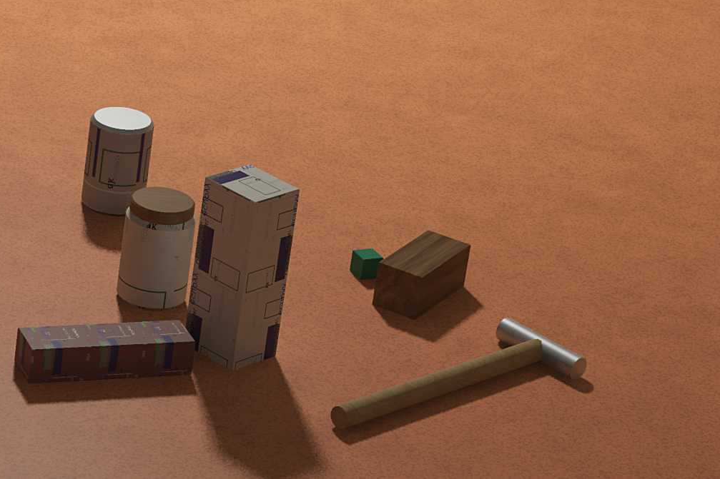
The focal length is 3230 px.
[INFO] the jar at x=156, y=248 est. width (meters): 0.08
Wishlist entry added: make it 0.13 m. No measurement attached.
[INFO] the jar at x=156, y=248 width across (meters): 0.08
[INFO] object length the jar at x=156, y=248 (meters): 0.14
